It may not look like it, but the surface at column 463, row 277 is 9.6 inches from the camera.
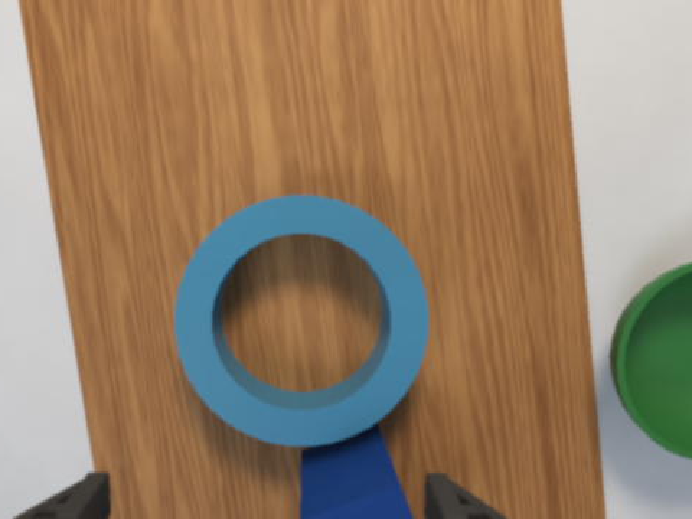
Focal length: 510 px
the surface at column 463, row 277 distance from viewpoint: 9.6 inches
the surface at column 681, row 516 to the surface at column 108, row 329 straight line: 11.5 inches
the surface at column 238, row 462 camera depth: 9.5 inches
